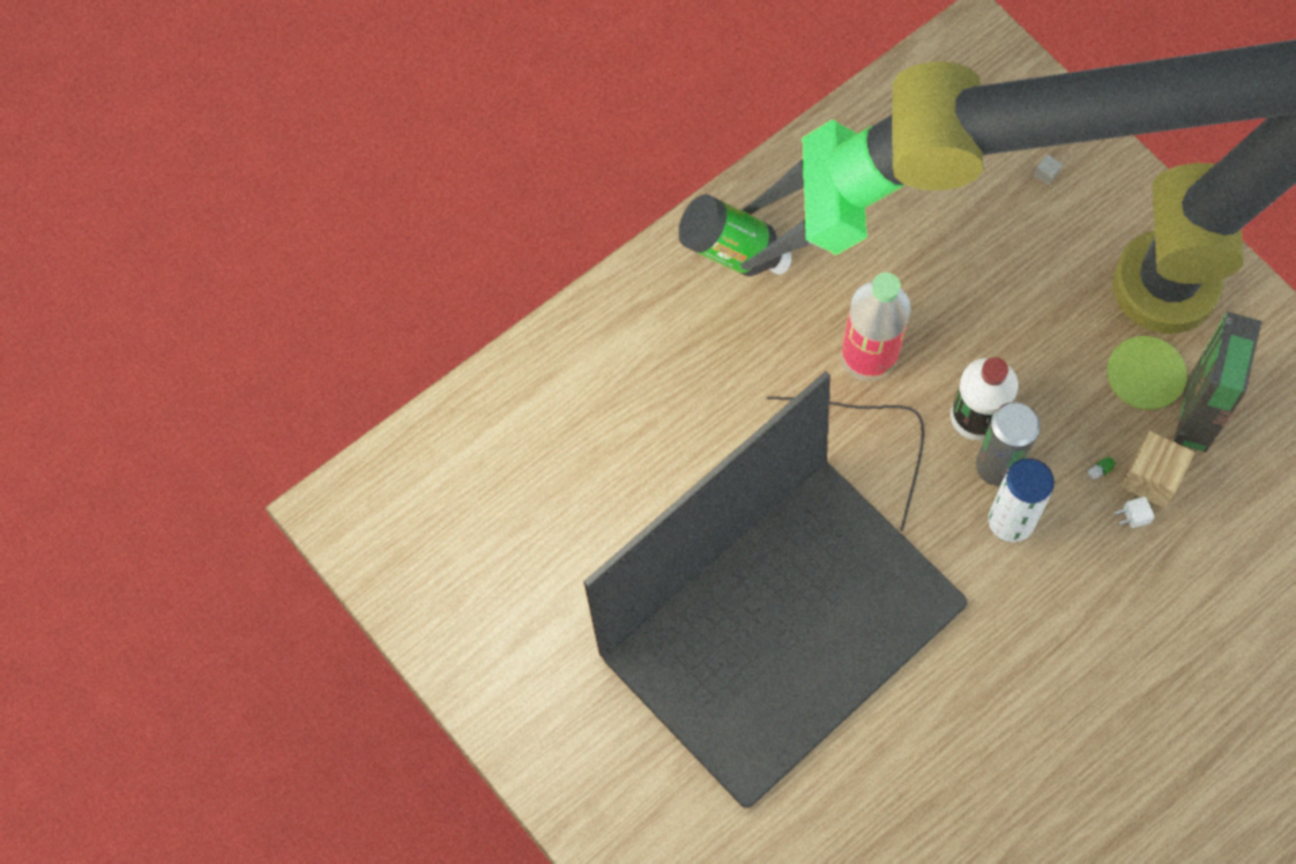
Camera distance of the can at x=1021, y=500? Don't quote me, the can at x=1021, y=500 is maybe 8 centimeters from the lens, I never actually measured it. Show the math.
Actual size ≈ 5.2 cm
Endpoints: (999, 489), (1042, 510)
Apparent size = √((1042 − 999)² + (510 − 489)²) = 48 px
Focal length ≈ 2220 px
Distance from the camera = focal length × actual size / apparent size = 2220 × 5.2 / 48 = 240.5 cm
